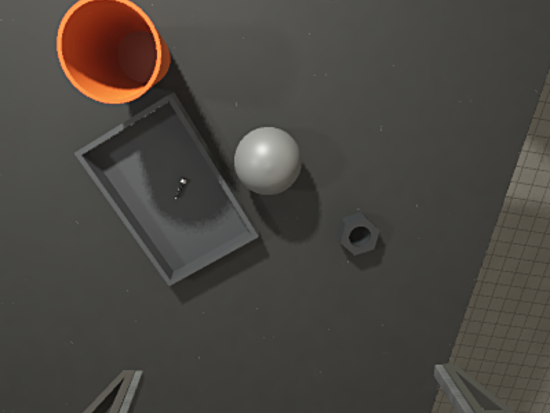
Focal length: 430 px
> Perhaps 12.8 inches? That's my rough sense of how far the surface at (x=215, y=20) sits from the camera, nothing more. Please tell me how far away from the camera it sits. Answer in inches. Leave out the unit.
16.4
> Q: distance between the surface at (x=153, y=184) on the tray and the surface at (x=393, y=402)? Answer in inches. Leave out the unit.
16.2
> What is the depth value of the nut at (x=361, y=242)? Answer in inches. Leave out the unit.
19.1
